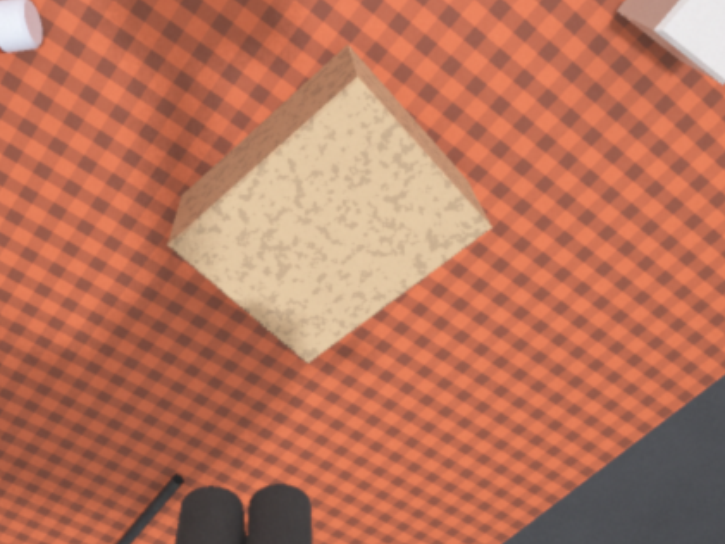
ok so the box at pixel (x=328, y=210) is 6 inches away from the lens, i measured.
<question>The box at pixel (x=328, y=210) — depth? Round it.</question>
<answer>6 inches</answer>
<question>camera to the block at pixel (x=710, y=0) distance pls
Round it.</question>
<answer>6 inches</answer>
